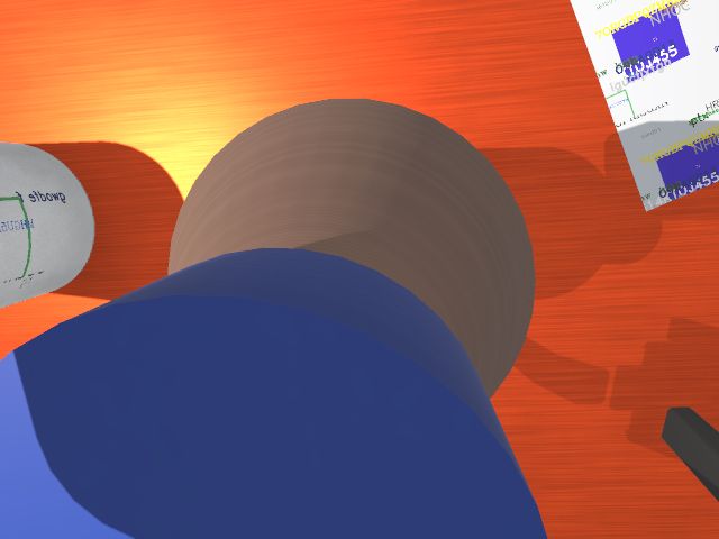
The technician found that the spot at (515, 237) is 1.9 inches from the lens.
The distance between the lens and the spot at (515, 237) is 1.9 inches.
